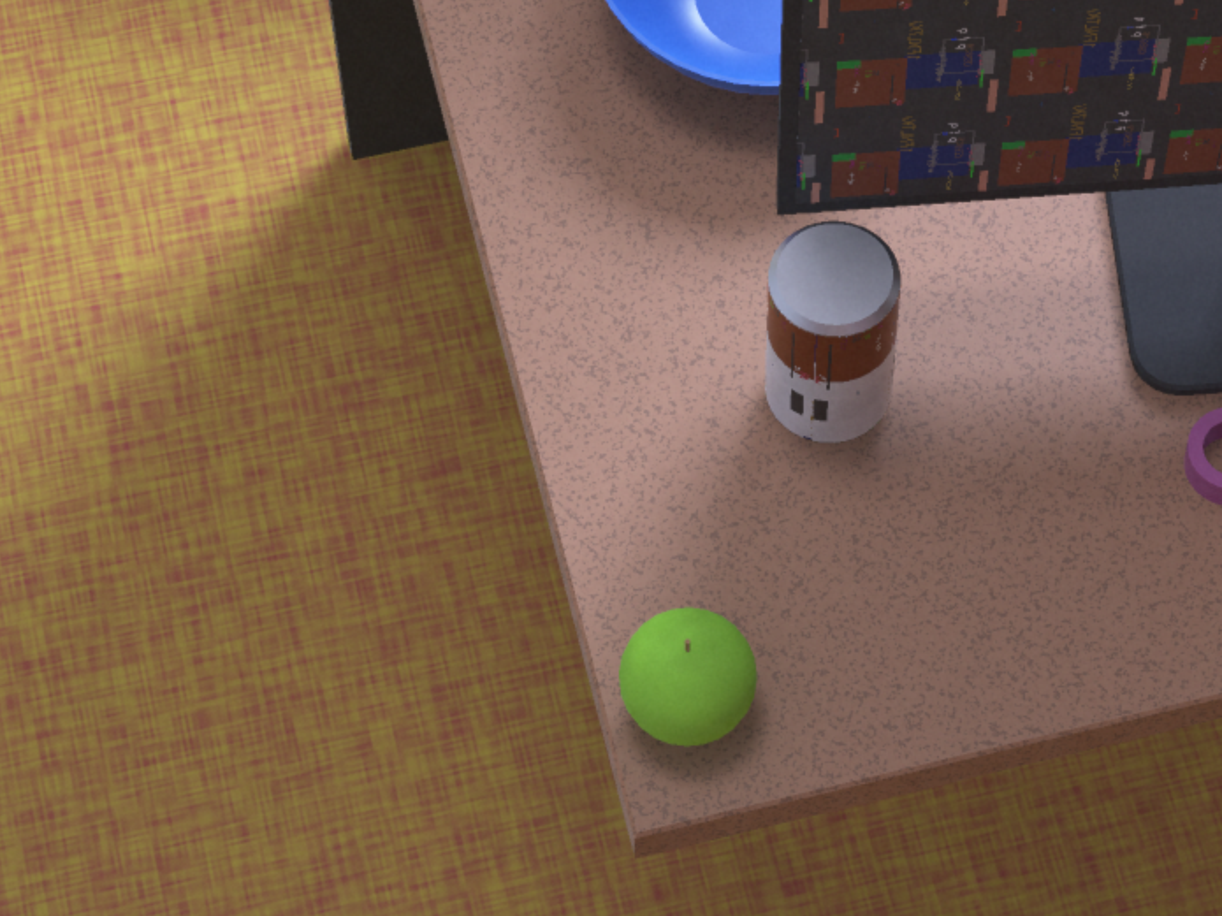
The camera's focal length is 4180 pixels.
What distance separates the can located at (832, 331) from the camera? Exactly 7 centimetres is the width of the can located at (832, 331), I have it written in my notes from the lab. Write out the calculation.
Actual size = 7.0 cm (your figure)
Edges: (766, 330), (894, 333)
Size in pixels = sqrt((894 - 766)**2 + (333 - 330)**2) = 128 px
Depth = focal length * actual size / size in pixels = 4180 * 7.0 / 128 = 228.6 cm
